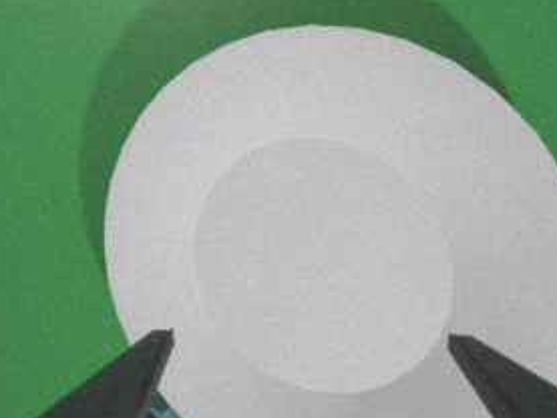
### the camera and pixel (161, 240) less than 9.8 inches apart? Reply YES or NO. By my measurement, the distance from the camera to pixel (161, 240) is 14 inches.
NO.

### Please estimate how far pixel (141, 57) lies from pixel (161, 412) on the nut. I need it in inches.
Approx. 11.5 inches.

